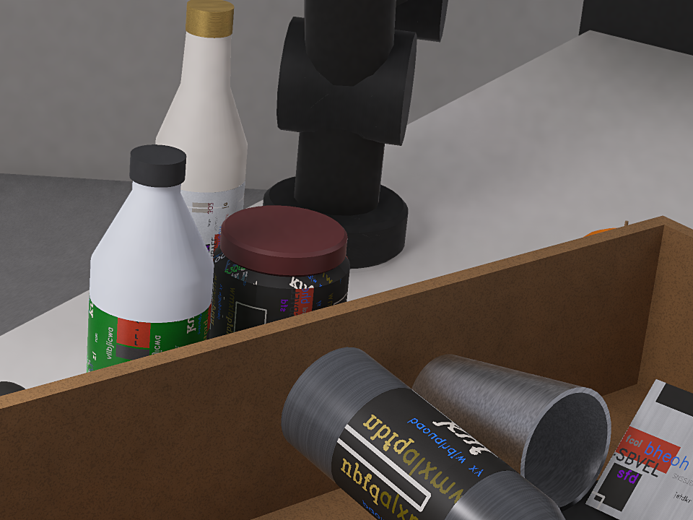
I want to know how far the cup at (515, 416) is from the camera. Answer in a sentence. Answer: The distance from the camera to the cup at (515, 416) is 39.9 in.
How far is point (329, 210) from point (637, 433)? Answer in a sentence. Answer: The vector from point (329, 210) to point (637, 433) has a length of 17.1 in.
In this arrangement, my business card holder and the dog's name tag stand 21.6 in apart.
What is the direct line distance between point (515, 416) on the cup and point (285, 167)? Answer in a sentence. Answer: The vector from point (515, 416) on the cup to point (285, 167) has a length of 103.7 in.
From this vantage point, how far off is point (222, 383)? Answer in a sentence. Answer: The camera depth at point (222, 383) is 40.6 in.
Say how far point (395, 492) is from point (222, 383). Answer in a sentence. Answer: The Euclidean distance from point (395, 492) to point (222, 383) measures 6.6 in.
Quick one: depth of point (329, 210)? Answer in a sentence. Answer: In camera coordinates, point (329, 210) has a depth of 56.1 in.
